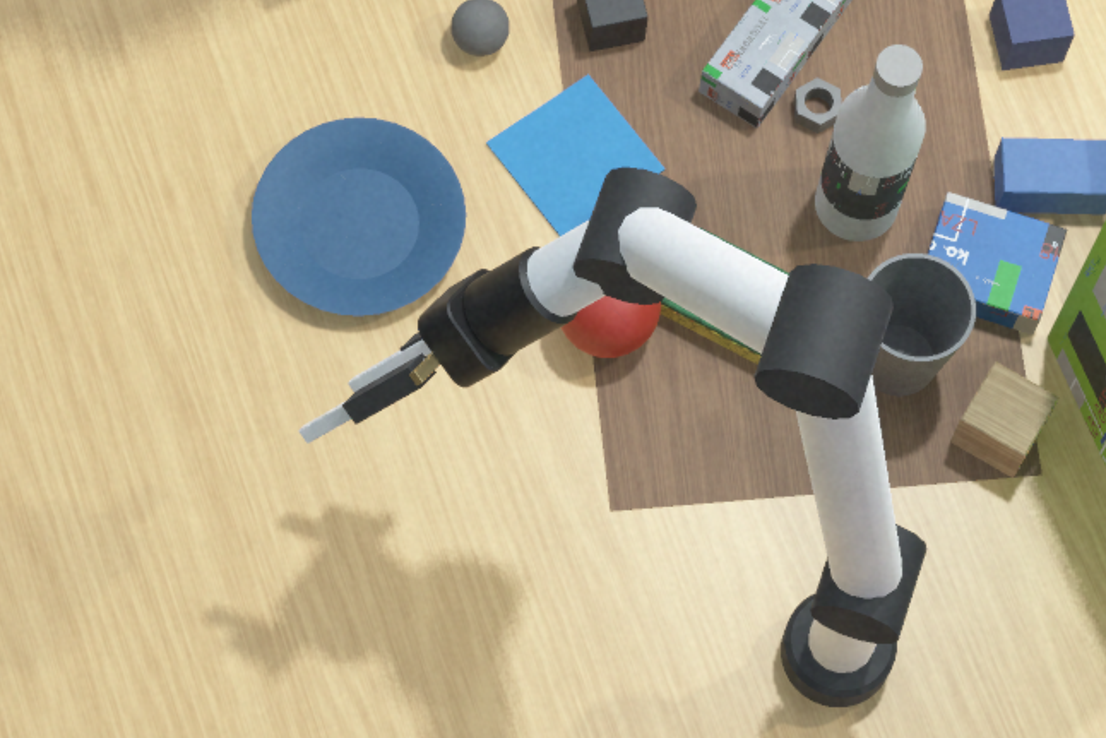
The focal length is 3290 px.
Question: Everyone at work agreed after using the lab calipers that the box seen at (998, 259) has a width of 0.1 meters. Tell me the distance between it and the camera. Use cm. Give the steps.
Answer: True size = 10.0 cm (given)
Edge pixels: (930, 244), (1051, 282)
Apparent size = sqrt((1051 - 930)^2 + (282 - 244)^2) = 127 px
Depth = focal length * true size / apparent size = 3290 * 10.0 / 127 = 259.1 cm
